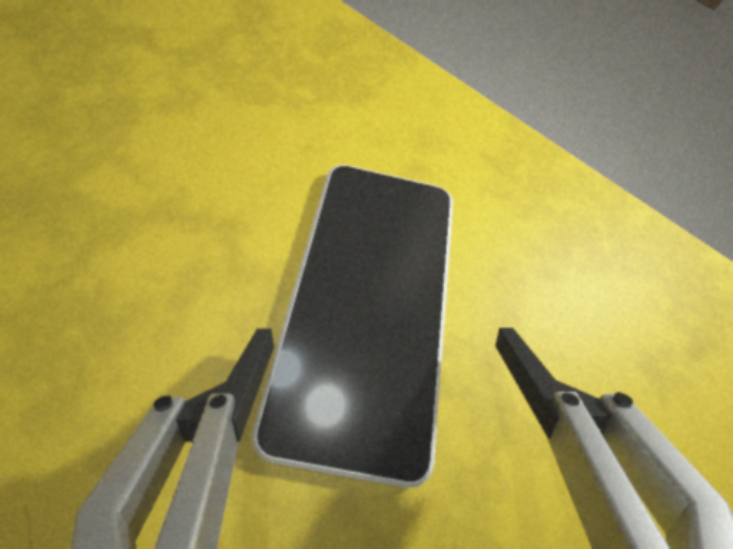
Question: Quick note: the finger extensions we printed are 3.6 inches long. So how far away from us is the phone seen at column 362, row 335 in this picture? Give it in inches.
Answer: 5.5

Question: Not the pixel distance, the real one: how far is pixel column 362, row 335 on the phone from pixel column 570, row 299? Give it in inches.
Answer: 4.4

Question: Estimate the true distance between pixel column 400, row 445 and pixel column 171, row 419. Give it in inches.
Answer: 3.1

